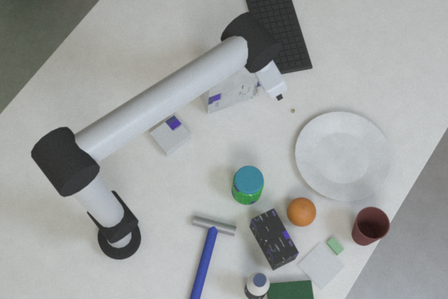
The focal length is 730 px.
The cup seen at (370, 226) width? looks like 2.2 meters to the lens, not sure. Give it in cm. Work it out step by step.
Depth ≈ 178.4 cm
Opposite edges: (351, 234), (386, 215)
Size in the image = sqrt((386 - 351)^2 + (234 - 215)^2) = 40 px
Physical size = depth * size in the image / focal length = 178.4 * 40 / 730 = 9.8 cm
